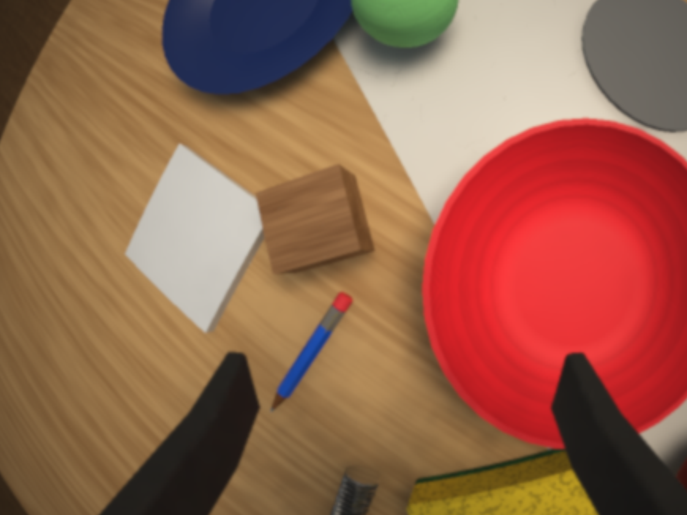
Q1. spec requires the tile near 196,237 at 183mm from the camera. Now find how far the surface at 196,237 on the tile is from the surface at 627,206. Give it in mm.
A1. 240mm

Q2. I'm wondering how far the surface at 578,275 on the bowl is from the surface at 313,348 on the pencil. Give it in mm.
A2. 142mm

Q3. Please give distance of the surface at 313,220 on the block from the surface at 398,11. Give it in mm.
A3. 107mm

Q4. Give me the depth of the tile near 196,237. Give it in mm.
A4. 249mm

